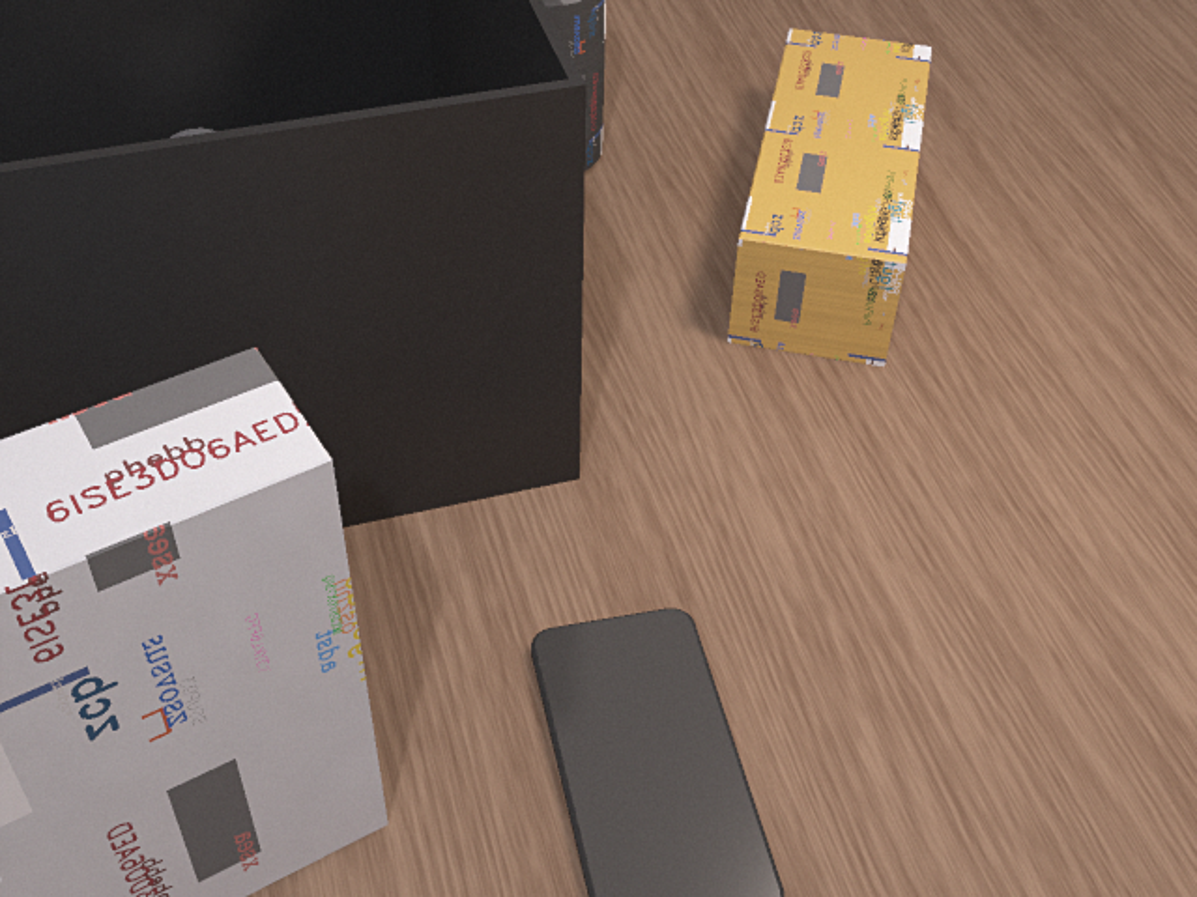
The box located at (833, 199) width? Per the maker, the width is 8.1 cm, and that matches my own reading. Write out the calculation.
True span = 8.1 cm, as given
Answer: 8.1 cm
